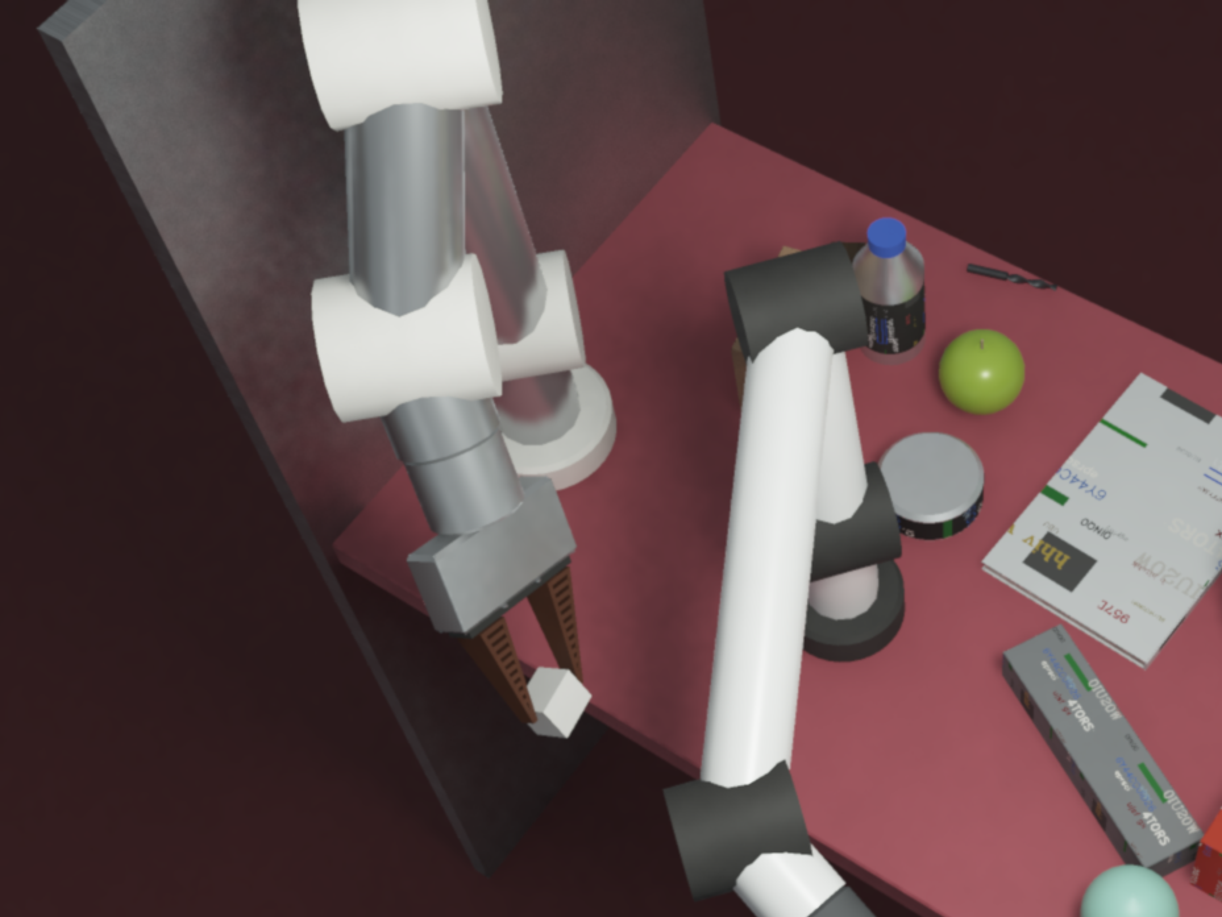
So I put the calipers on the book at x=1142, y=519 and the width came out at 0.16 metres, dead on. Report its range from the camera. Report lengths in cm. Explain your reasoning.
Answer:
True size ≈ 16.0 cm (as stated)
Opposite edges: (1068, 459), (1218, 575)
Apparent size = √((1218 − 1068)² + (575 − 459)²) = 190 px
Focal length ≈ 2070 px
Distance from the camera = focal length × true size ÷ apparent size = 2070 × 16.0 ÷ 190 = 174.3 cm
